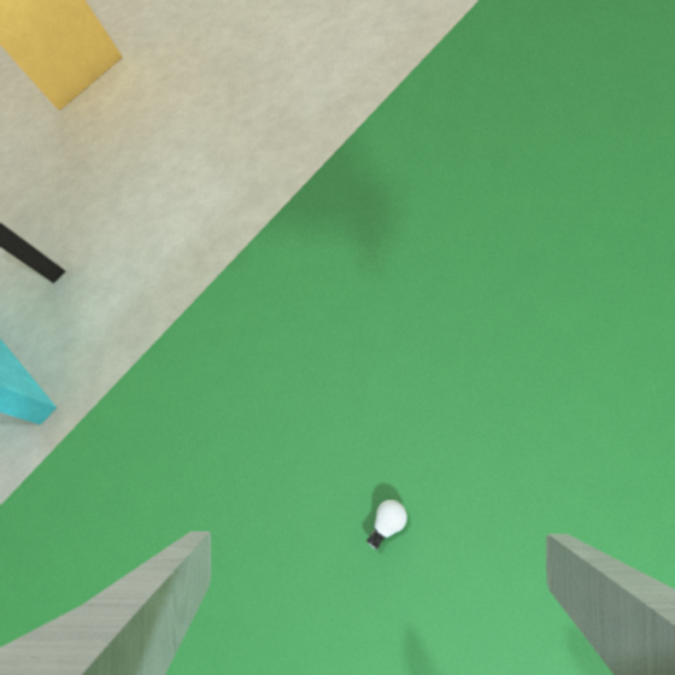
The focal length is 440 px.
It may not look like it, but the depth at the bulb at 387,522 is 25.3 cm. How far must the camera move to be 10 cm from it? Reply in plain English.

It works out to 15.3 cm.

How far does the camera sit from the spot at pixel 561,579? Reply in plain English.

The depth of the spot at pixel 561,579 is 8.9 cm.

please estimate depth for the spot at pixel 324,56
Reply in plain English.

Relative to the camera, the spot at pixel 324,56 sits at a depth of 153.2 cm.

